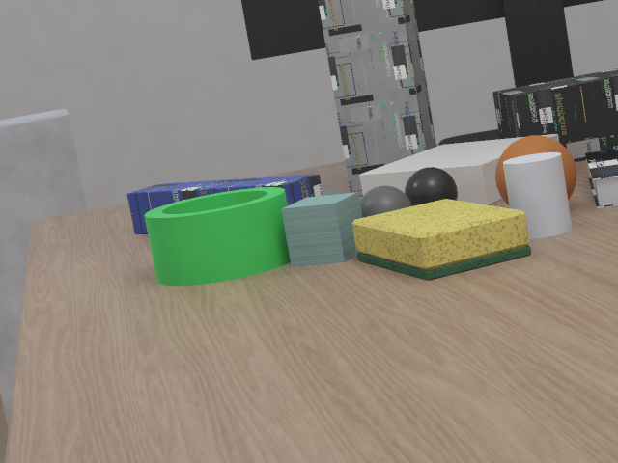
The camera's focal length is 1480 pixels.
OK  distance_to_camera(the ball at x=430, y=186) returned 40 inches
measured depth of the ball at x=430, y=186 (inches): 40
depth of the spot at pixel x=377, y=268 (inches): 35
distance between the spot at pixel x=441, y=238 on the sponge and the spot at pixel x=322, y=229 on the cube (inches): 5
